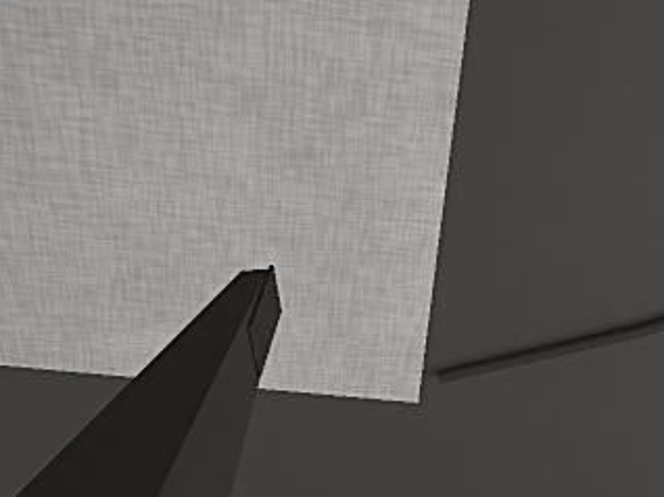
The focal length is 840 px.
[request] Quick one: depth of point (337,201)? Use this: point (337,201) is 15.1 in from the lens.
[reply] 15.1 in.
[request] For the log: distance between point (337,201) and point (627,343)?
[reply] 6.3 in.
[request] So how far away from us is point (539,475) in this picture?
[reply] 18.2 in.
